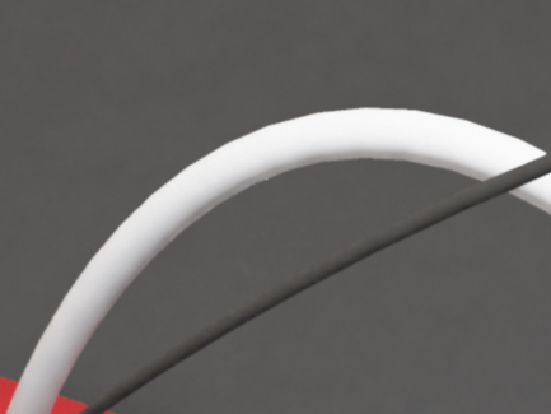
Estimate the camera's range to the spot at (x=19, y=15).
0.847 metres.
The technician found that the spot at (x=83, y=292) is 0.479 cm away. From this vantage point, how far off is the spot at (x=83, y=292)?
Roughly 0.479 metres. The 0.479 cm figure must have the wrong number or unit.
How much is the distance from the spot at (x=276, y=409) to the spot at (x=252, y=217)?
0.108 metres.
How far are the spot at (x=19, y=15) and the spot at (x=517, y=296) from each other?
0.298 metres.
